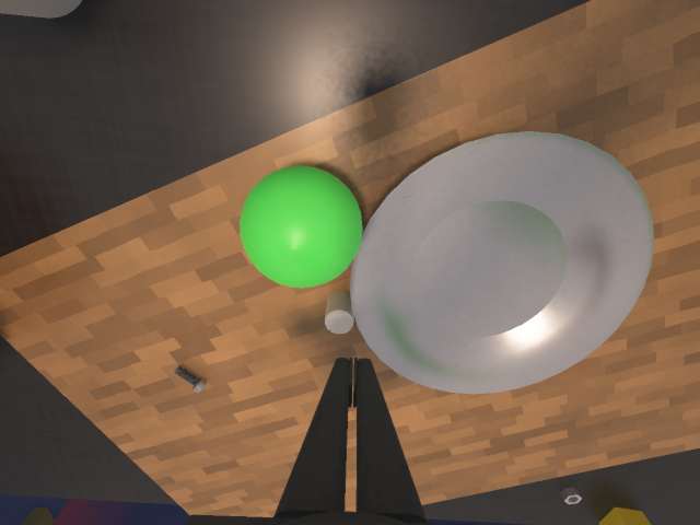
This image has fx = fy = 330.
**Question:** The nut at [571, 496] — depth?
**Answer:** 0.283 m.

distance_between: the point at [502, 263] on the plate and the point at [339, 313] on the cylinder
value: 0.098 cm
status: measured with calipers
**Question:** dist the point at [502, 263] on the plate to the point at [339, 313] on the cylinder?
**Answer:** I think there's been a mix-up: it looks like 0.098 m, not 0.098 cm.

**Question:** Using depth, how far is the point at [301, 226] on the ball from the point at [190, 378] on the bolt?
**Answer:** 0.166 m.

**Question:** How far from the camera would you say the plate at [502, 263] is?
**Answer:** 0.191 m.

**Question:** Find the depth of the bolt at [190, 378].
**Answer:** 0.23 m.

